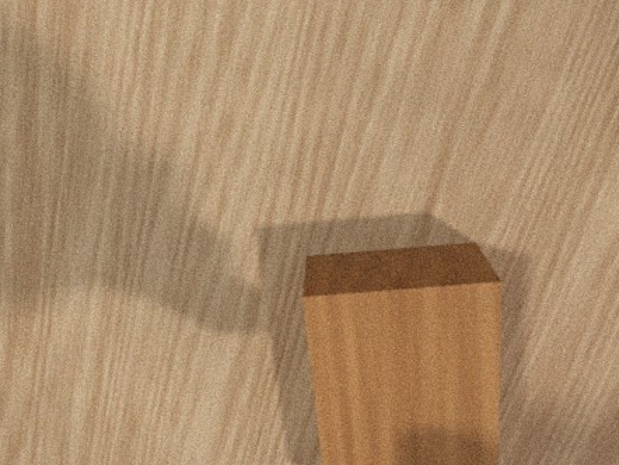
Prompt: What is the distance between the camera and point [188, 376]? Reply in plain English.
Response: The camera is 18.9 cm from point [188, 376].

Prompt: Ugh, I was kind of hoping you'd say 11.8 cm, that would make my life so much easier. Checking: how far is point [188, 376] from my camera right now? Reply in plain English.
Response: Roughly 18.9 cm from the viewpoint.

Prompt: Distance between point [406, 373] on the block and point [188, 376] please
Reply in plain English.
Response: Estimated: 7.8 cm.

